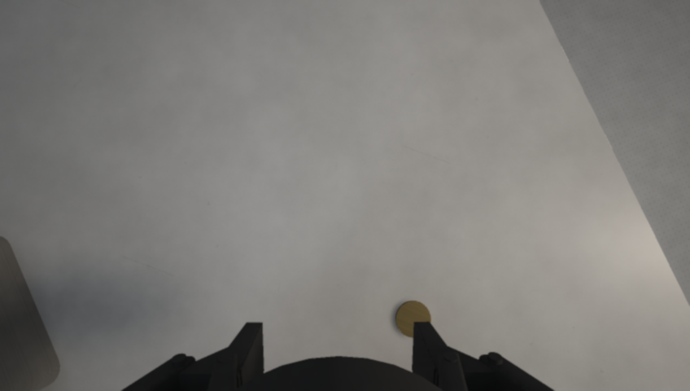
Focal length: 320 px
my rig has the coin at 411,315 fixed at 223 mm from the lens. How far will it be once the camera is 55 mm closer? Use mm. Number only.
168
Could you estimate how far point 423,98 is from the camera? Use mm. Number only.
242
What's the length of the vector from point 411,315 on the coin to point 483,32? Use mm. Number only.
224
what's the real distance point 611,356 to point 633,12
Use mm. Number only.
1229
